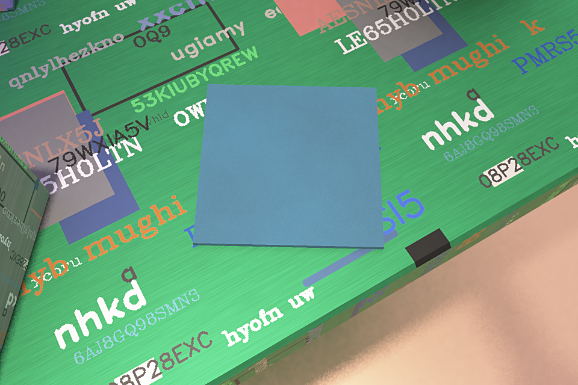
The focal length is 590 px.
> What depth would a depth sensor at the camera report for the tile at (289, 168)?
23.6 cm
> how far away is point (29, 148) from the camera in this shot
24.2 cm
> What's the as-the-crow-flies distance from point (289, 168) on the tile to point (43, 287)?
10.4 cm
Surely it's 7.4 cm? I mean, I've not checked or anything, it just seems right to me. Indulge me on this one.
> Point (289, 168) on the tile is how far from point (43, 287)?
10.4 cm
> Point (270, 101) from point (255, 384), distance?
86.6 cm
